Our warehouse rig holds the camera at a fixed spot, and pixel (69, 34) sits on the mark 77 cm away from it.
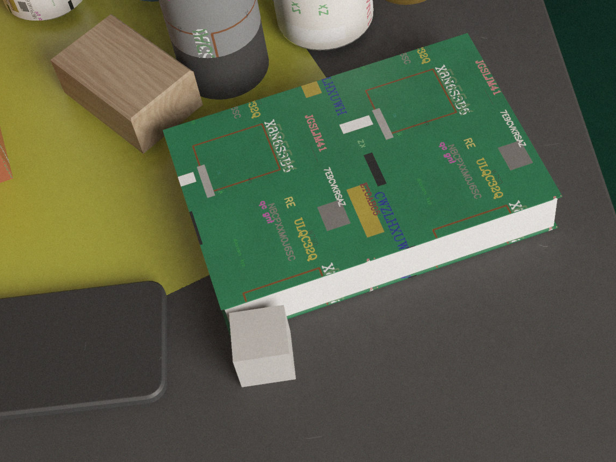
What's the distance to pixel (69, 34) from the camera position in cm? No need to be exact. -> 77 cm
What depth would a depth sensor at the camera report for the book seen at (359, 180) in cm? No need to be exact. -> 63 cm
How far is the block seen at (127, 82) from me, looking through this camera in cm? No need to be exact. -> 69 cm
